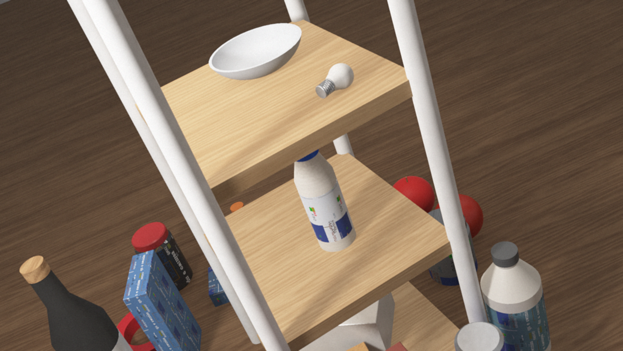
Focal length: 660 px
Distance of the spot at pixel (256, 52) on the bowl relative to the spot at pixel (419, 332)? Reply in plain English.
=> Measured point to point, the spot at pixel (256, 52) on the bowl and the spot at pixel (419, 332) are 43.3 cm apart.
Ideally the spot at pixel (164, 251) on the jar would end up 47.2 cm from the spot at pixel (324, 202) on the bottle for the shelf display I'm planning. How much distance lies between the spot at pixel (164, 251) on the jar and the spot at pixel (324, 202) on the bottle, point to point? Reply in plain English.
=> The straight-line distance between the spot at pixel (164, 251) on the jar and the spot at pixel (324, 202) on the bottle is 46.7 cm.
